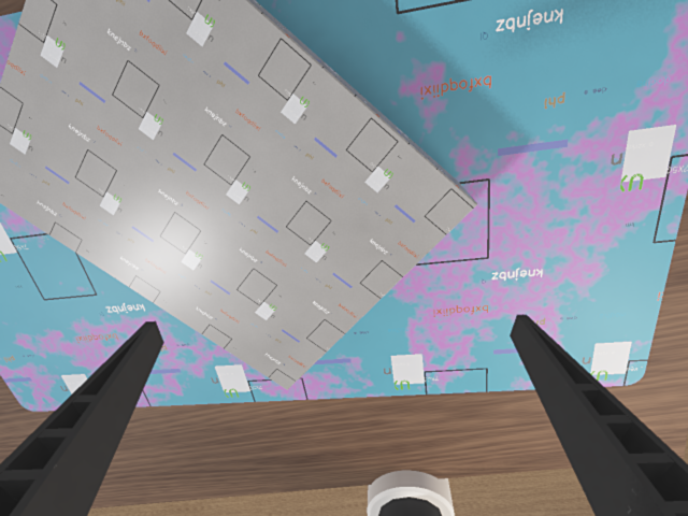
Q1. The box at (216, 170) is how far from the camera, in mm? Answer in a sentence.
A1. The depth is 208 mm.

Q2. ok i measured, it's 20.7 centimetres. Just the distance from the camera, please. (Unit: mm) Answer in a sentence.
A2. You said it's 207 mm.

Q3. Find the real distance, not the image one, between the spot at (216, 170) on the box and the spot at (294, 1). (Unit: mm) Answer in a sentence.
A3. It comes to 112 mm.

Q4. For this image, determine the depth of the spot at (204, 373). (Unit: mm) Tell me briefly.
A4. 347 mm from the camera.

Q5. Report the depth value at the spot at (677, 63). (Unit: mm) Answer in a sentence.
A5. The depth is 213 mm.

